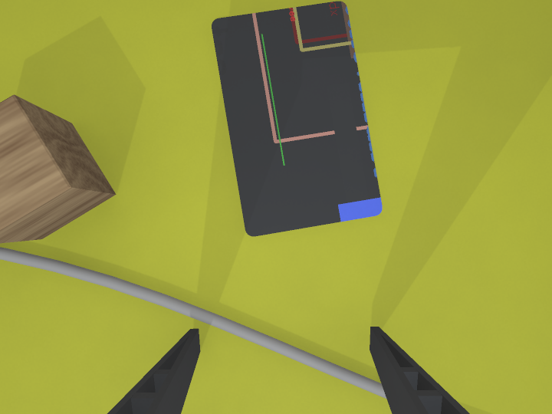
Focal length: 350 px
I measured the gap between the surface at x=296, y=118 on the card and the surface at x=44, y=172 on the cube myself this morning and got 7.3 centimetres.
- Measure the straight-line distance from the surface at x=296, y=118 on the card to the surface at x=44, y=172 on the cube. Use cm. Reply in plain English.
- You said it's 7.3 centimetres.
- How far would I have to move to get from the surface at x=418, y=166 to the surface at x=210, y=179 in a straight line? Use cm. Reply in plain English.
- Straight line: 6.9 centimetres.
